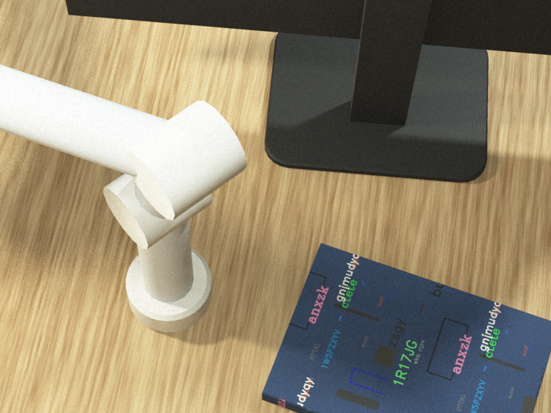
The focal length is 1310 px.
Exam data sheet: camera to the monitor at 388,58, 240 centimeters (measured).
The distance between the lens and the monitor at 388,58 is 240 centimeters.
